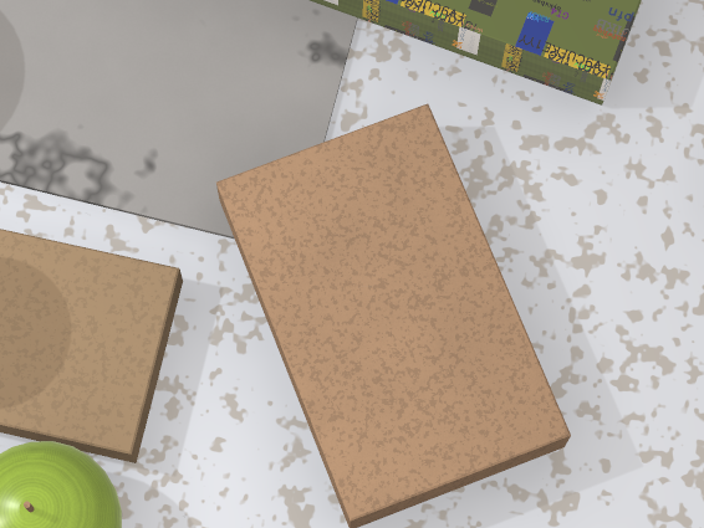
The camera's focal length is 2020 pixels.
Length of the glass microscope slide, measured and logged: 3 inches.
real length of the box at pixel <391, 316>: 5.9 inches
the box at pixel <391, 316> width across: 3.7 inches
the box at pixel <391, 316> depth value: 31.8 inches
